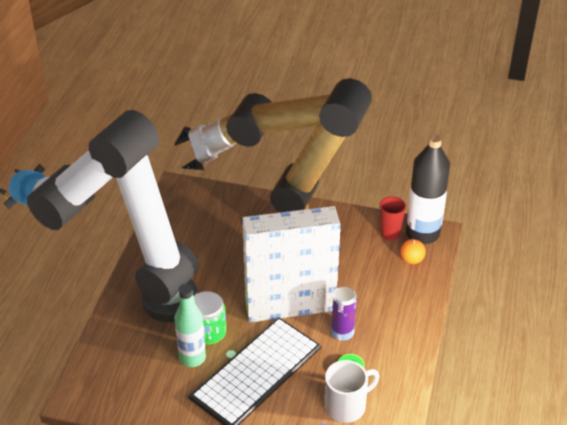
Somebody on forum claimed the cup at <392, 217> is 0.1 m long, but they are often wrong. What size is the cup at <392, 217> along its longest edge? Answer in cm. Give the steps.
Depth ≈ 262.3 cm
Edges: (392, 197), (392, 239)
Size in pixels = 239 − 197 = 42 px
Focal length ≈ 1040 px
Real size = depth × size in pixels / focal length = 262.3 × 42 / 1040 = 10.6 cm
